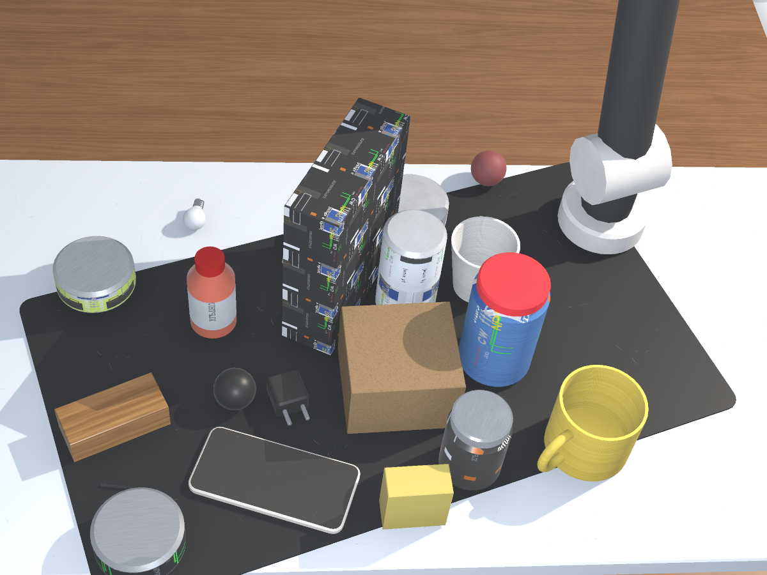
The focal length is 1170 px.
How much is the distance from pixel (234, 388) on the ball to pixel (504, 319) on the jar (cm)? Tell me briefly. Around 27.5 cm.
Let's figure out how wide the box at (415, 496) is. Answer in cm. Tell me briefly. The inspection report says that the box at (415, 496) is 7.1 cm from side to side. 7.1 cm
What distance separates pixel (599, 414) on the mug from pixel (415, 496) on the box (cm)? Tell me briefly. I get 24.8 cm.
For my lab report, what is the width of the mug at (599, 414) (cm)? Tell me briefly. 8.4 cm
